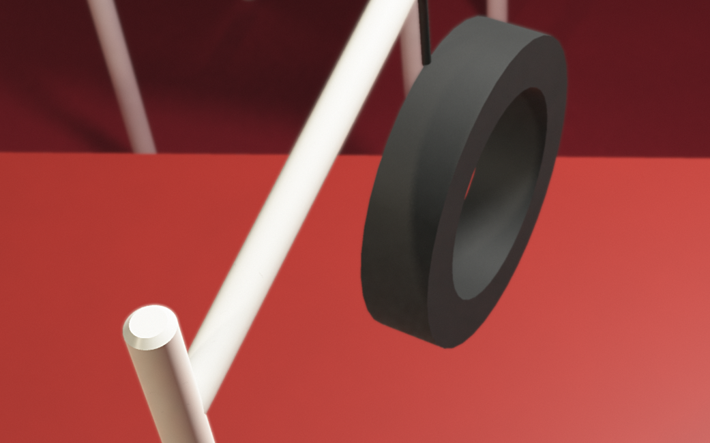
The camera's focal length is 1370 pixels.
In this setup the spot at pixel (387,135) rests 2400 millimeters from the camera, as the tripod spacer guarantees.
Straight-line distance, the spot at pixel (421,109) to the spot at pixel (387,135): 1855 millimeters.
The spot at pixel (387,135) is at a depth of 2400 millimeters.
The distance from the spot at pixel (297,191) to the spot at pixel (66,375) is 499 millimeters.
